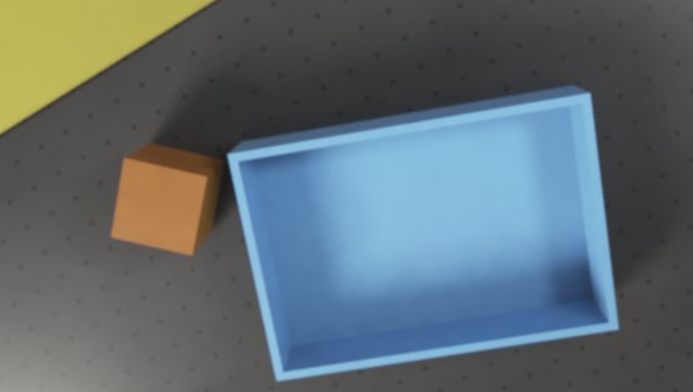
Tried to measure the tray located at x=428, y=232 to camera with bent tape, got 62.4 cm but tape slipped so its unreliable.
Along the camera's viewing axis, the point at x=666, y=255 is 34.5 cm out.
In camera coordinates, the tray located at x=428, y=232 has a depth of 34.6 cm.
